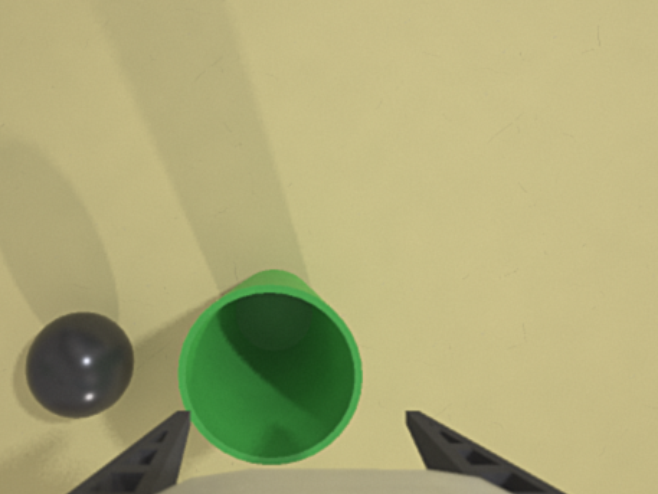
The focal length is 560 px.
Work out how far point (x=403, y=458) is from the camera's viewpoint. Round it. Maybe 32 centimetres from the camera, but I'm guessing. ~34 centimetres
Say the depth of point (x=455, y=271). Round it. ~33 centimetres
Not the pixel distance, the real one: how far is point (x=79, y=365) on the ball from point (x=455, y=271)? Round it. ~21 centimetres
